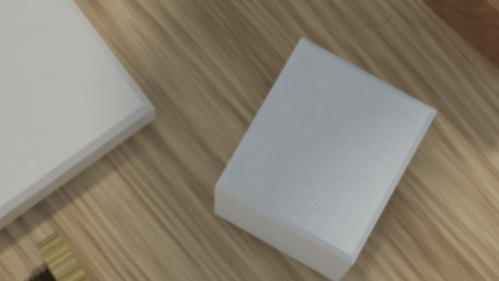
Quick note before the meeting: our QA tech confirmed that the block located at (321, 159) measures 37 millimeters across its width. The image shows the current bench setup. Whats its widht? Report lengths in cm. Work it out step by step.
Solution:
Actual span ≈ 3.7 cm (as stated)
There's nothing to calculate: the width is 3.7 cm.
